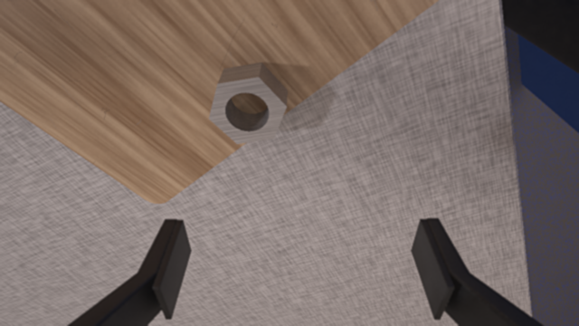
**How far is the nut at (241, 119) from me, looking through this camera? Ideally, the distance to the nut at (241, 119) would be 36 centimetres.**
Approximately 21 centimetres.

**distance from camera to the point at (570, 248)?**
Approximately 152 centimetres.

